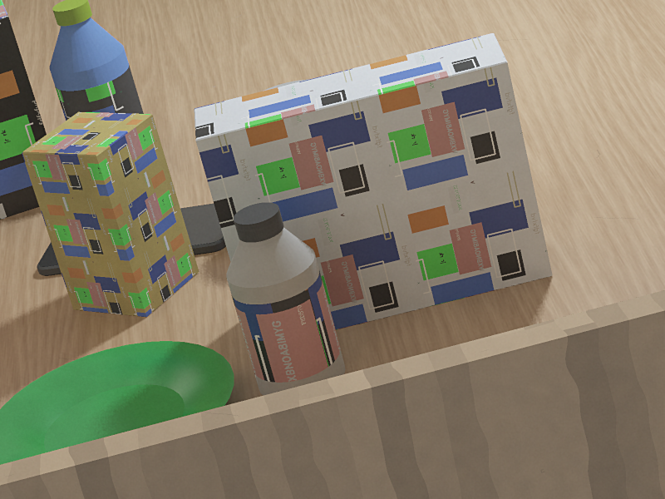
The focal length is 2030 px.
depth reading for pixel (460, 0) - 6 feet
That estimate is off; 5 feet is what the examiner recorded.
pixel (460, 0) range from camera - 5 feet
